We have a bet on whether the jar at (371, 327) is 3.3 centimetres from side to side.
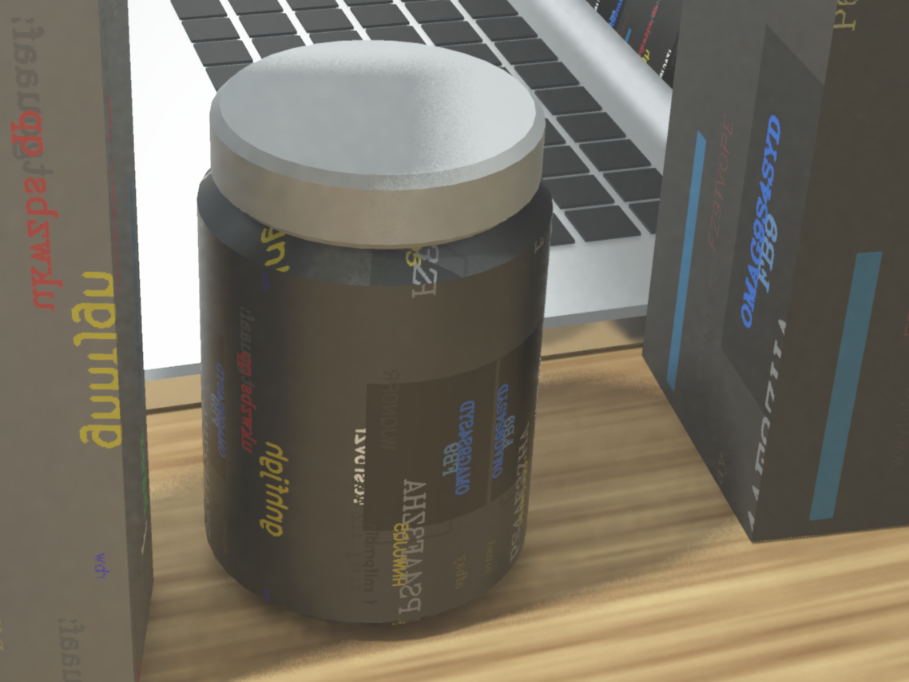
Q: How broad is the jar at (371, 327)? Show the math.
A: Distance ≈ 38.2 cm
Opposite edges: (200, 333), (542, 333)
Span in the image = 542 - 200 = 342 px
Focal length ≈ 1940 px
Physical span = distance * span in the image / focal length = 38.2 * 342 / 1940 = 6.7 cm
